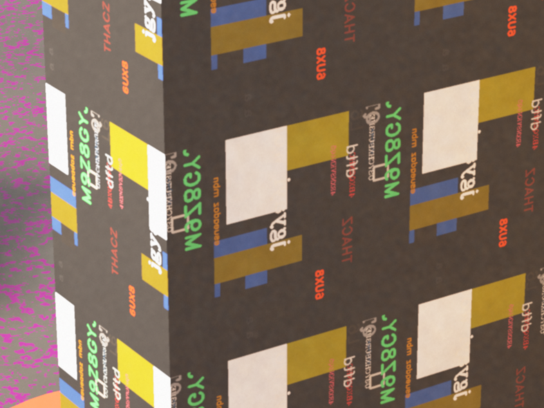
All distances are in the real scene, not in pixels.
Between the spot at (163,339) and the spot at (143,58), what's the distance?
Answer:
65 mm
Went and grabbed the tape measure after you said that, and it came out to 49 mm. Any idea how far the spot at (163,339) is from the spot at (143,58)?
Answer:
49 mm
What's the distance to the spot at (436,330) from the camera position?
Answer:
406 mm
